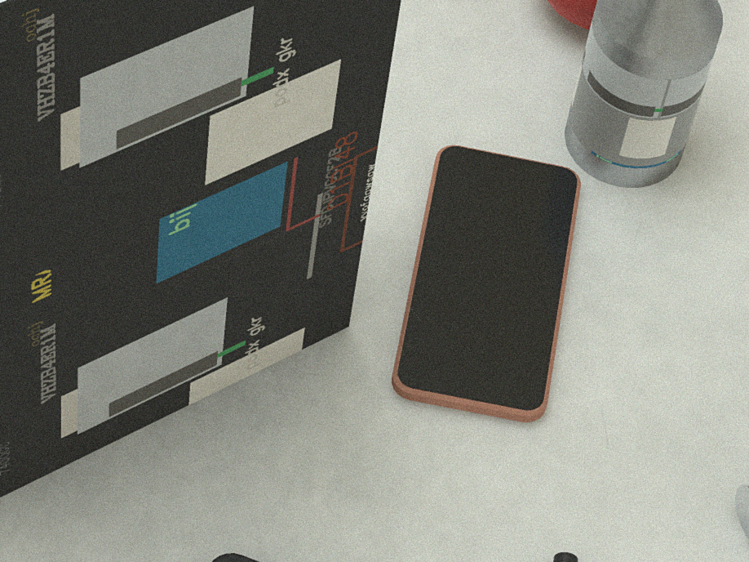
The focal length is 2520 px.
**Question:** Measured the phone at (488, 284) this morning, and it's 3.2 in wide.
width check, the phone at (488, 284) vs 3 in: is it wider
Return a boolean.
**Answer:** True

